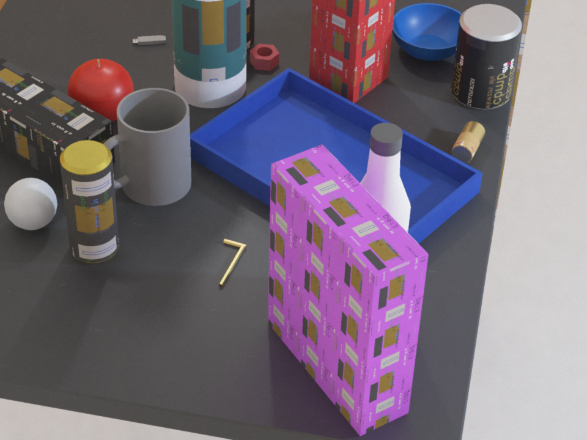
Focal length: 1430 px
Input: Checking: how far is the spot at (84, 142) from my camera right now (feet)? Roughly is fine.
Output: 5
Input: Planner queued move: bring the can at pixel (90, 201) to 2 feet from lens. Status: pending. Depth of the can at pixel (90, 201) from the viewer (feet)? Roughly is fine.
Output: 5
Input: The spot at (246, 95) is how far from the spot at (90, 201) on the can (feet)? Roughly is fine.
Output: 1
